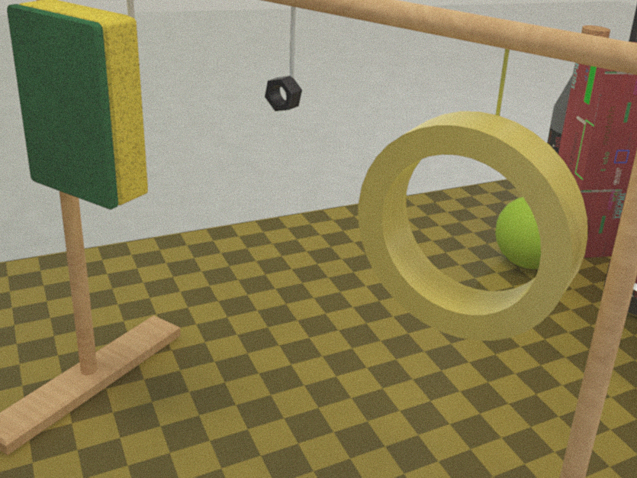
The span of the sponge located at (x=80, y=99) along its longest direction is 11.6 centimetres.
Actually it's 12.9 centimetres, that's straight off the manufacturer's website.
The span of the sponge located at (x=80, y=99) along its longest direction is 12.9 centimetres.
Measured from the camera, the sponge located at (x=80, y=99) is 45.2 centimetres away.
